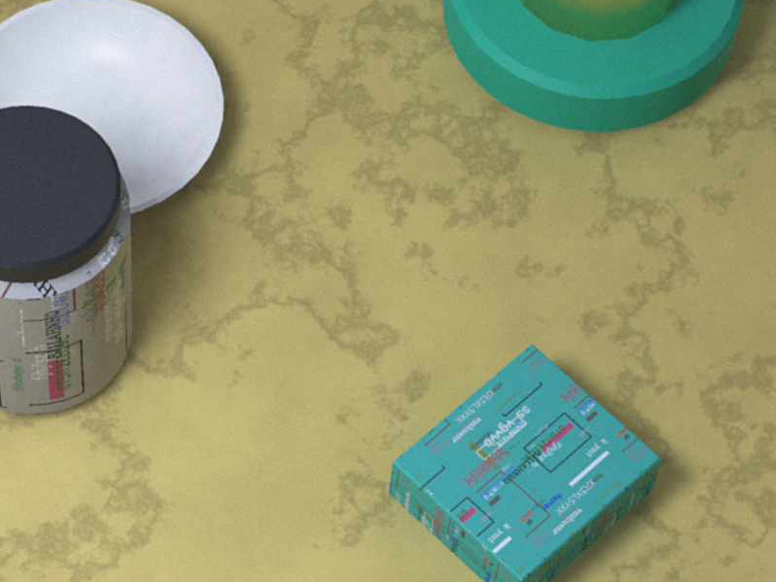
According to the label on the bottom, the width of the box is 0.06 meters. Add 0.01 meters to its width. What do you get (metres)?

0.07 meters

